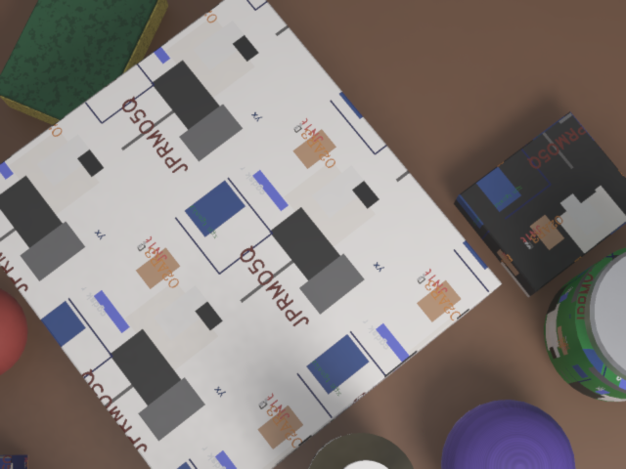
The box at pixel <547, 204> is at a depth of 65 cm.
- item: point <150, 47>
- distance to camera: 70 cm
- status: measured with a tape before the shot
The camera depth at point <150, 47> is 70 cm.
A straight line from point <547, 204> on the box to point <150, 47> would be 27 cm long.
